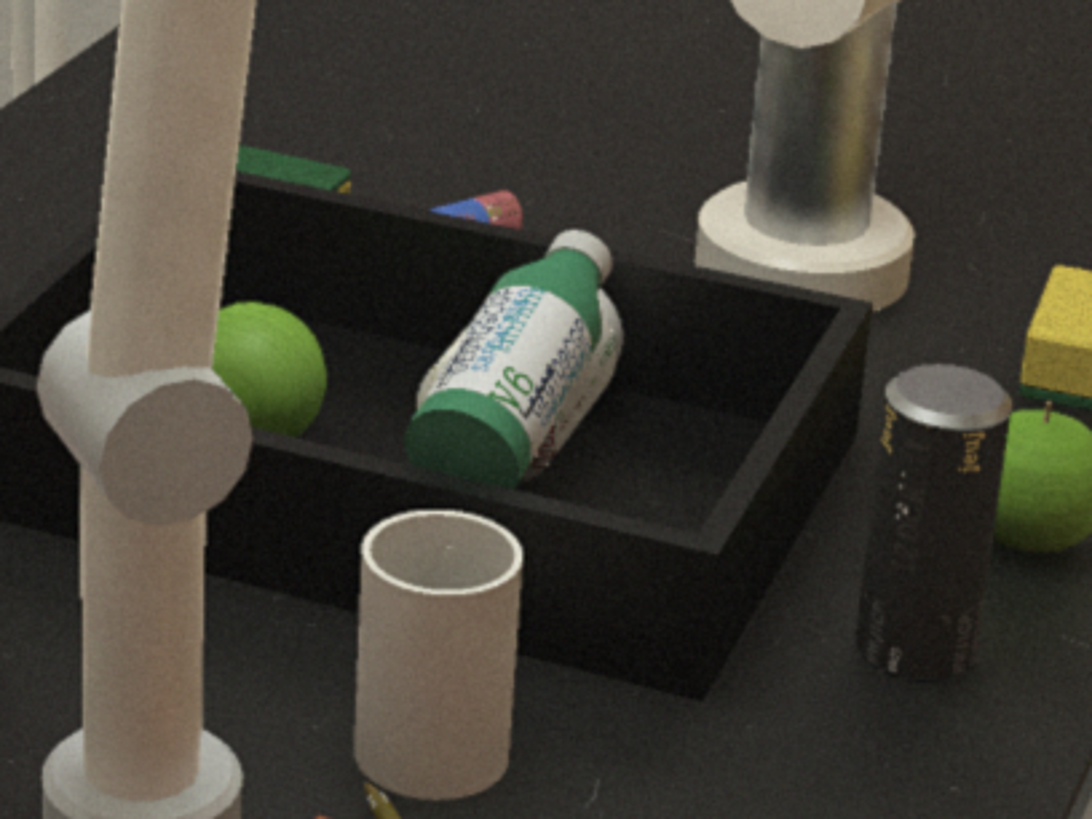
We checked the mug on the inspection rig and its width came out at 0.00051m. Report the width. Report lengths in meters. 0.00051m can't be right. It looks like about 0.06m.
